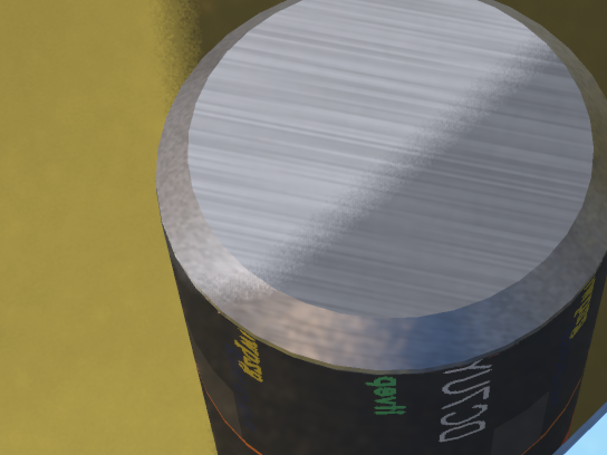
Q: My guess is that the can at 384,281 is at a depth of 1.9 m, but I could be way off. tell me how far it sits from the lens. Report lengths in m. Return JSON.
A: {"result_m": 0.163}
